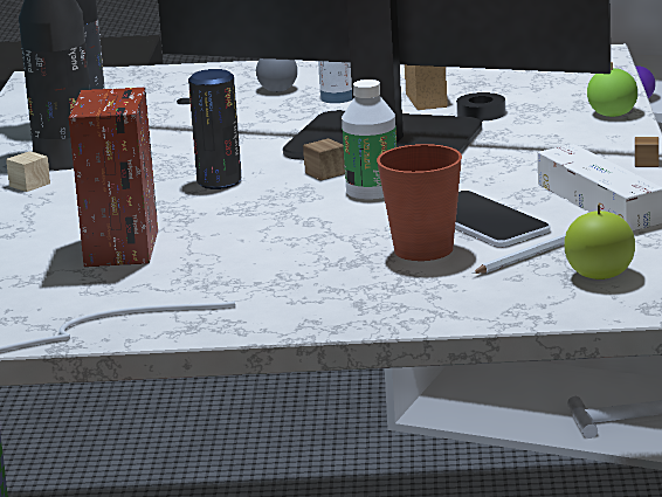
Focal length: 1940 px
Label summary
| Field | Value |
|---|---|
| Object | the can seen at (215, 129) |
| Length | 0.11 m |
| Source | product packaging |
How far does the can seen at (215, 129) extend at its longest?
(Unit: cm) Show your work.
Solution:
Physical size ≈ 11.0 cm (from the question)
No estimate is needed, so the answer is 11.0 cm.
